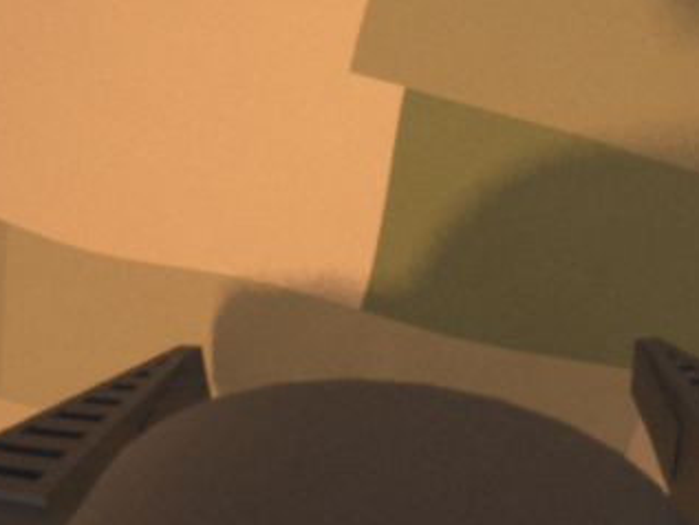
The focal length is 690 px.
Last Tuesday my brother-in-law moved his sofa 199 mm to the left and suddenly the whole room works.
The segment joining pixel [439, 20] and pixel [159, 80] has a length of 63 mm.
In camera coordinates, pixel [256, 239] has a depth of 147 mm.
